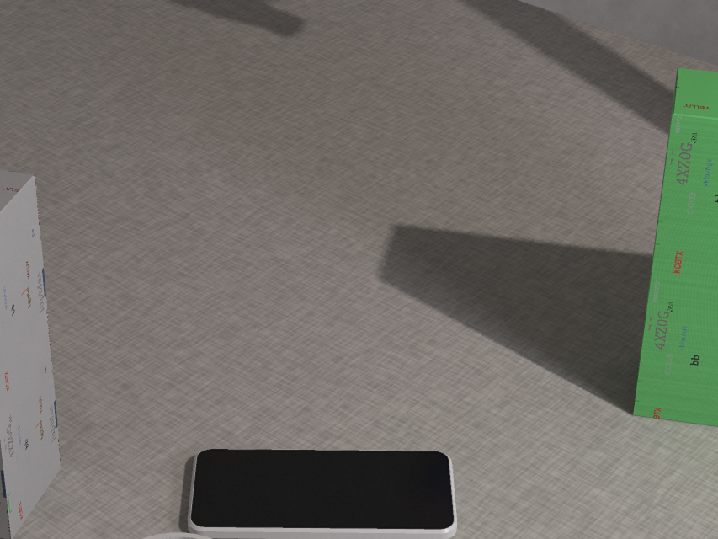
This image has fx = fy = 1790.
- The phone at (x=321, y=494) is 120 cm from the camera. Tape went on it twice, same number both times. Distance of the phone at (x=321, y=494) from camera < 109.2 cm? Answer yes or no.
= no
